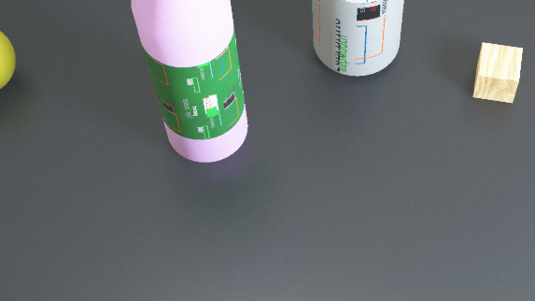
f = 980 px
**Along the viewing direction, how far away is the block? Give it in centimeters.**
It's roughly 91 cm from the lens.

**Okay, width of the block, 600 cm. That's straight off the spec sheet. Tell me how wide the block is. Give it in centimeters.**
That 600 cm doesn't fit this picture. I'd estimate 3.9 cm.

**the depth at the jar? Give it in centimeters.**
About 84.9 cm.

